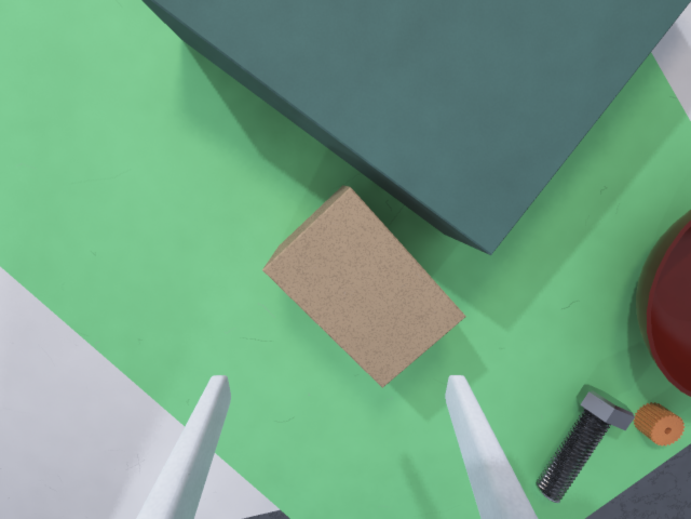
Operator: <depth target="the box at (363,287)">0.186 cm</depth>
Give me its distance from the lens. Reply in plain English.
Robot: I think there's been a mix-up: it looks like 0.186 m, not 0.186 cm.
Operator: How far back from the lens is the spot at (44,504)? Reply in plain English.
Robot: The camera is 0.282 m from the spot at (44,504).
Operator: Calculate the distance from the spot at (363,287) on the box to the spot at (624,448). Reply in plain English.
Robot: About 0.29 m.
